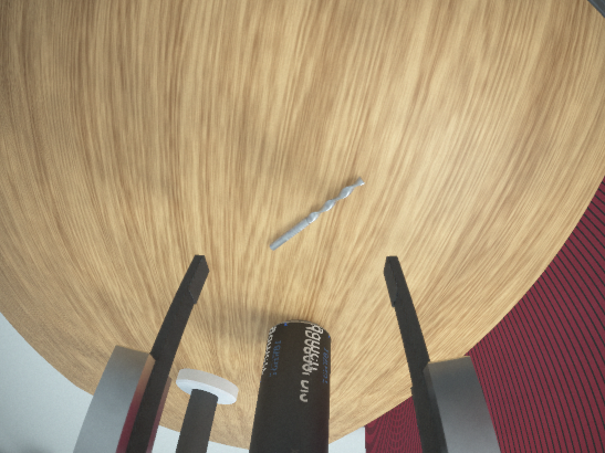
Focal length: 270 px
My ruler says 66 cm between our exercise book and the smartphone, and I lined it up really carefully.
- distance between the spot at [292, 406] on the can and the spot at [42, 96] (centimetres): 26.6
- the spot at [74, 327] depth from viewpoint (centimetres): 32.3
